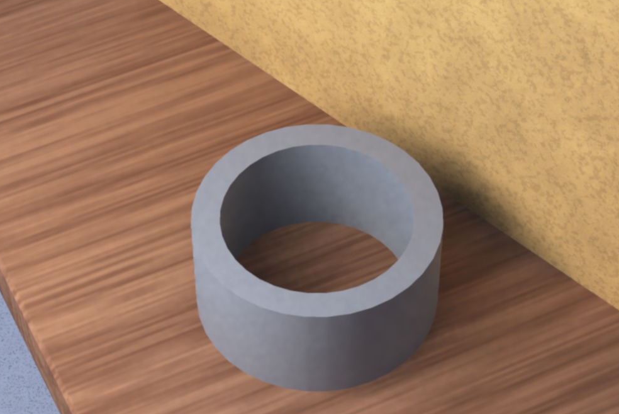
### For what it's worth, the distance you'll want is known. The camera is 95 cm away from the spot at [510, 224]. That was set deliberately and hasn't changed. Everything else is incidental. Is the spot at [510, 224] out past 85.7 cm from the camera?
Yes.

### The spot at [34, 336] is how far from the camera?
92 cm.

